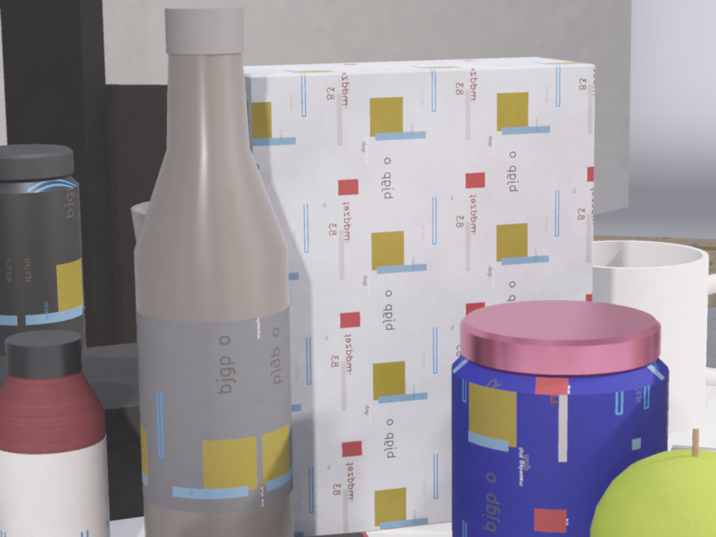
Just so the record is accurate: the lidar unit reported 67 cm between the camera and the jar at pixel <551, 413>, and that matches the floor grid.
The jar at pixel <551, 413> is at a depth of 67 cm.
